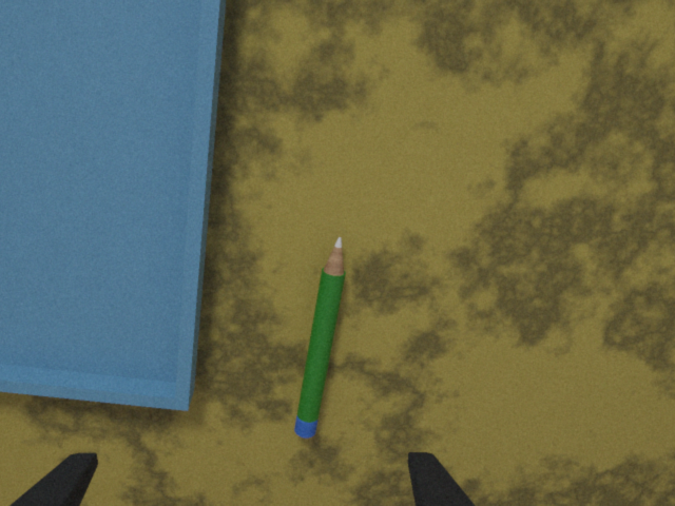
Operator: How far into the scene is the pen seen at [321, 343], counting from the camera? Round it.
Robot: 22 cm
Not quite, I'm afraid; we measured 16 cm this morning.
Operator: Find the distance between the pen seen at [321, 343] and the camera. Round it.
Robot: 16 cm
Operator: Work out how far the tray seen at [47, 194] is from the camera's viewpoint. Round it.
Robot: 14 cm
